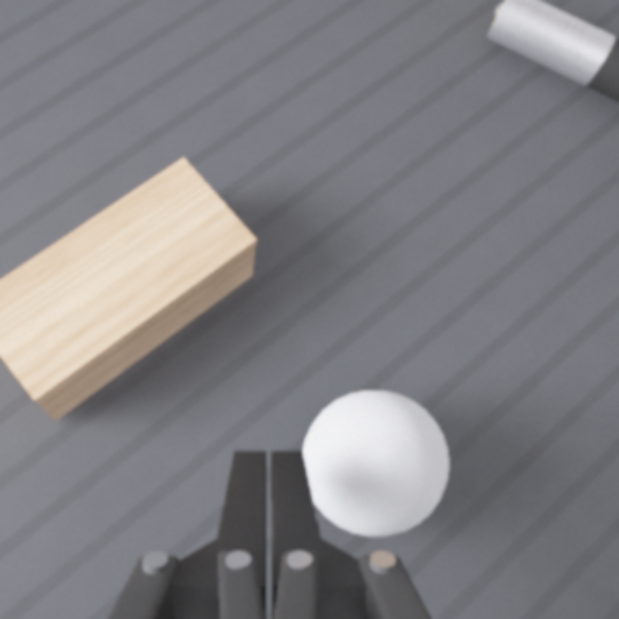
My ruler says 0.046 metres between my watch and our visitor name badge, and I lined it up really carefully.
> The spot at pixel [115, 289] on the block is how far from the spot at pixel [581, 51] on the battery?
0.187 metres.
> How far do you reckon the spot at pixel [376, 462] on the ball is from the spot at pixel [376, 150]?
0.126 metres.
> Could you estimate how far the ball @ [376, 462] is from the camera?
0.18 metres.
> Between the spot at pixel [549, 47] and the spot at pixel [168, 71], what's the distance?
0.138 metres.
